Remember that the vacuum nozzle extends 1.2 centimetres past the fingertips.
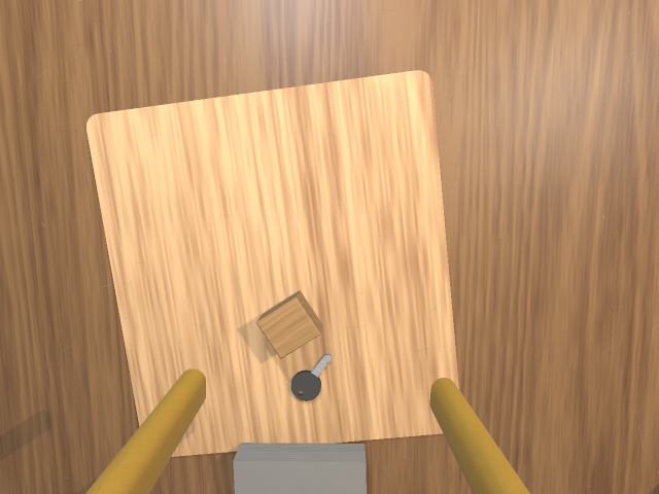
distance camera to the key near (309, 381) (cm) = 30.7
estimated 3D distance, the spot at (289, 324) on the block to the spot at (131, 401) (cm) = 15.7
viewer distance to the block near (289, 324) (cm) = 28
